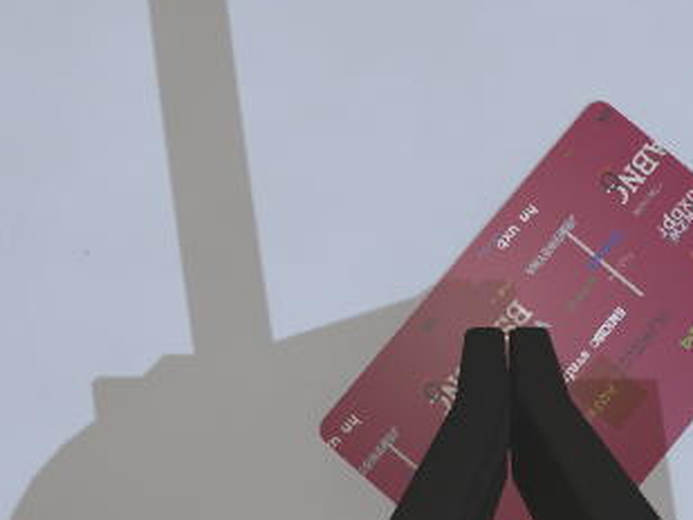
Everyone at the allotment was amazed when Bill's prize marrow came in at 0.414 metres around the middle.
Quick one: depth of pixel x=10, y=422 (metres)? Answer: 0.183
